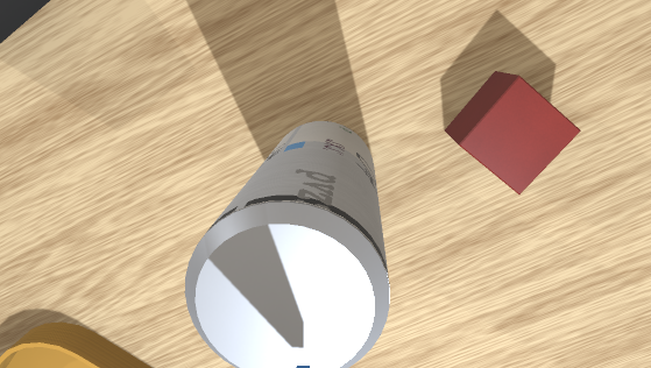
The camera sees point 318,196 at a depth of 11.8cm.
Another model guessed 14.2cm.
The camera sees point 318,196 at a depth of 11.8cm.
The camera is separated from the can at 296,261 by 11cm.
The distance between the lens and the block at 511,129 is 19.3cm.
